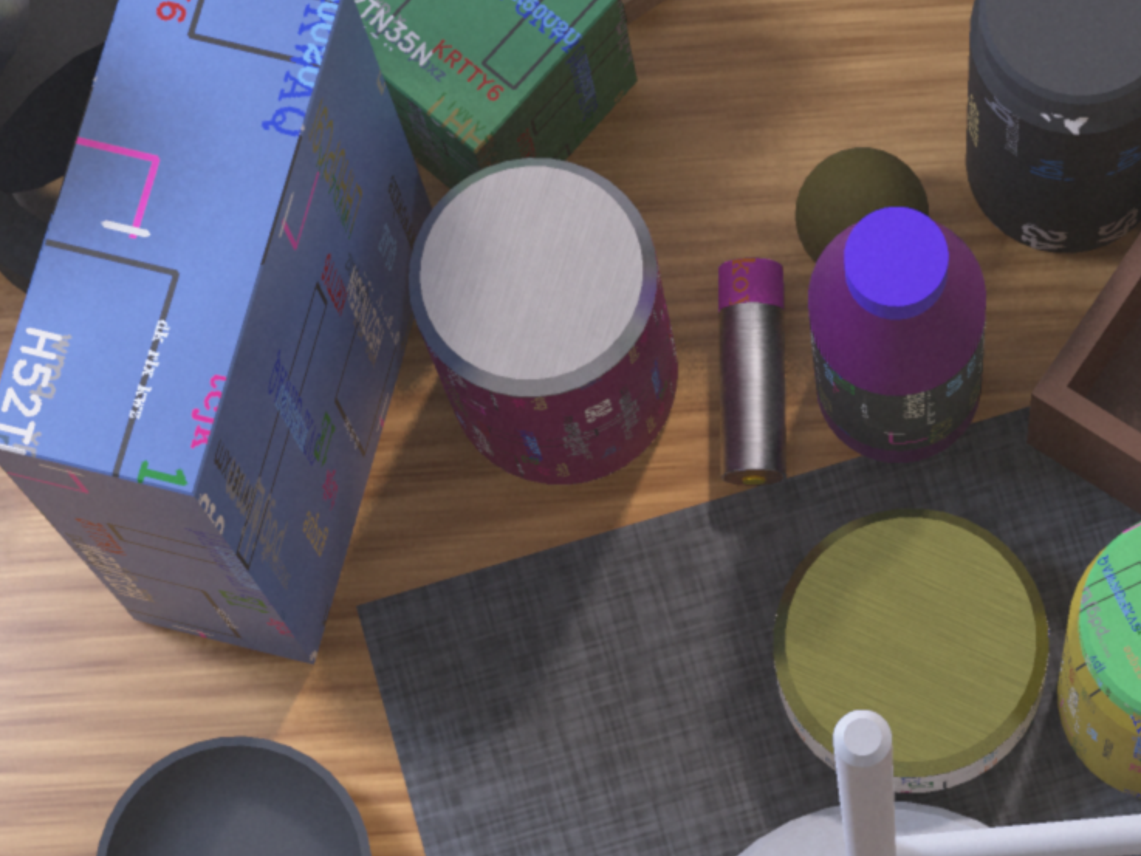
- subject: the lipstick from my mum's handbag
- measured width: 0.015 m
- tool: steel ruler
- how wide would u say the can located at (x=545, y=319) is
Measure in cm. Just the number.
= 7.1
